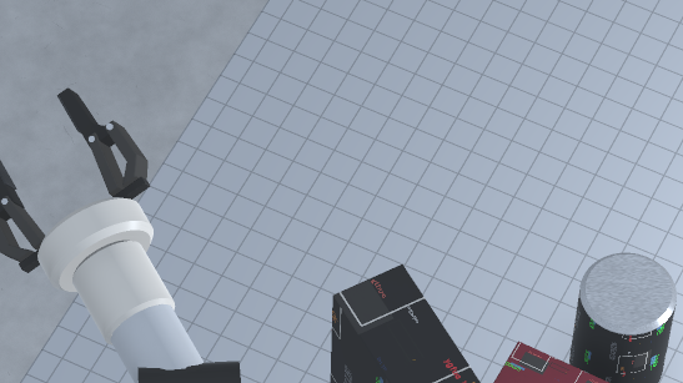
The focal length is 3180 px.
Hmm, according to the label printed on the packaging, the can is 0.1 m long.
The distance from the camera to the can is 2.34 m.
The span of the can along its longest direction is 0.1 m.
